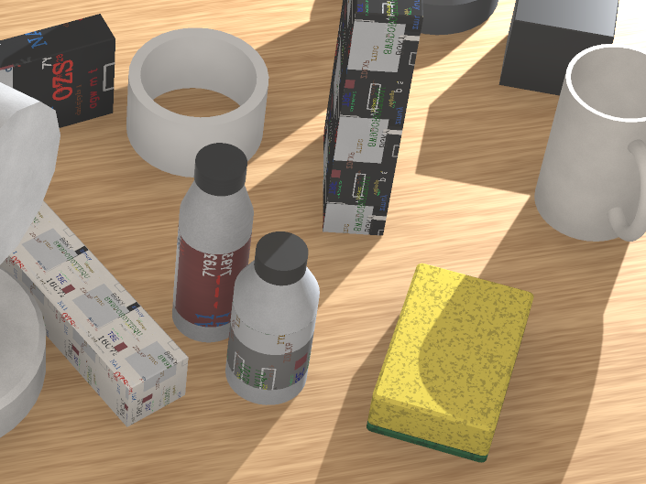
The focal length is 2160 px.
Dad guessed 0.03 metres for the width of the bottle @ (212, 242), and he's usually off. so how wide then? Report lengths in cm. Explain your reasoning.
Distance from the camera ≈ 126.7 cm
Endpoints: (178, 239), (250, 245)
Size in pixels = sqrt((250 - 178)^2 + (245 - 239)^2) = 72 px
Actual size = distance from the camera * size in pixels / focal length = 126.7 * 72 / 2160 = 4.2 cm
